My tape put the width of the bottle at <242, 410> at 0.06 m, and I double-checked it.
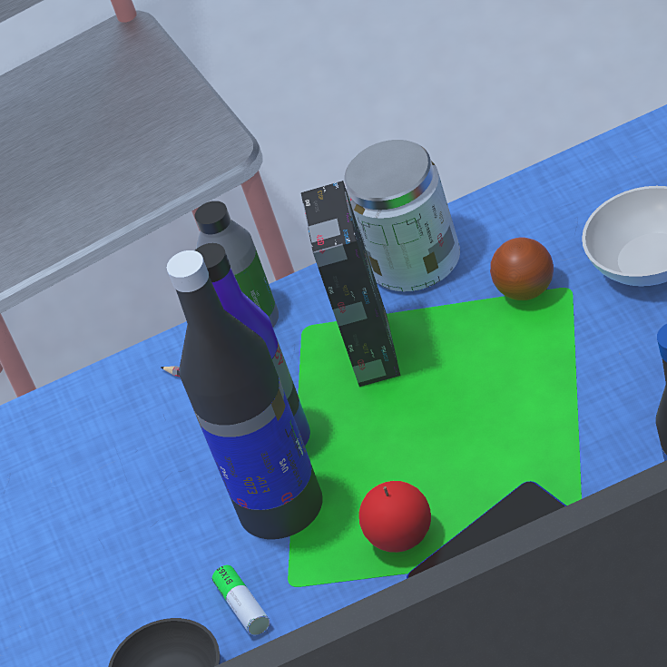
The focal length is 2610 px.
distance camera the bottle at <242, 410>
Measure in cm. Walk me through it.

Actual size = 6.0 cm (from the question)
Edge pixels: (193, 410), (278, 377)
Size in pixels = √((278 − 193)² + (410 − 377)²) = 91 px
Depth = focal length × actual size / size in pixels = 2610 × 6.0 / 91 = 172.1 cm
